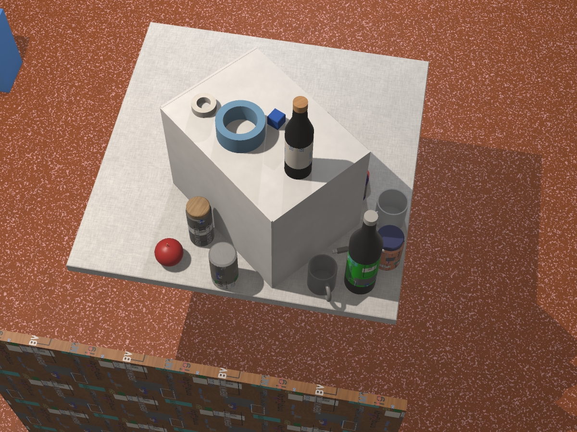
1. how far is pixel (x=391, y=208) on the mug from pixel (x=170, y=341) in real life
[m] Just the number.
0.9
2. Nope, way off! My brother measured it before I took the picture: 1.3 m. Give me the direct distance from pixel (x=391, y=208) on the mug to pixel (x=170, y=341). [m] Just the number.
1.3
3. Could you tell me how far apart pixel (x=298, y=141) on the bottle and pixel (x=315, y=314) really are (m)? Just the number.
1.6
